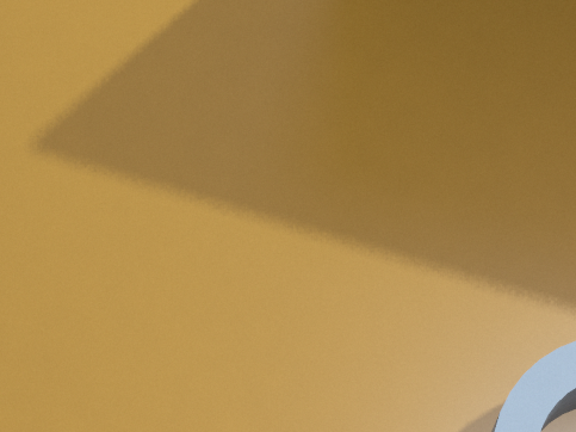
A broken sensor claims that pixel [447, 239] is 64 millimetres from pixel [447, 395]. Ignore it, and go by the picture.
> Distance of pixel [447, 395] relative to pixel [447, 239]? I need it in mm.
77 millimetres
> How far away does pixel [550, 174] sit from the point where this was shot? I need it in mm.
707 millimetres
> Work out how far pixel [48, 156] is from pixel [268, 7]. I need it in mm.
136 millimetres
